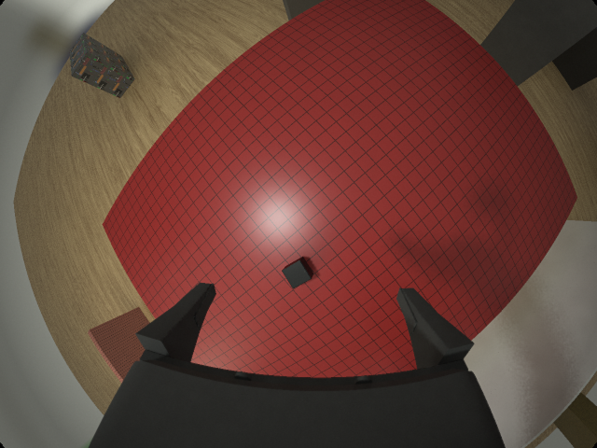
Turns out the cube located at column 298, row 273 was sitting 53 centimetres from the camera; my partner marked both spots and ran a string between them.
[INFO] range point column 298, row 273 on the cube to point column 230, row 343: 35 centimetres.
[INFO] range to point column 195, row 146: 62 centimetres.
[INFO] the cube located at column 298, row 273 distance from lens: 53 centimetres.
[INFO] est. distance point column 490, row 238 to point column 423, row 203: 24 centimetres.
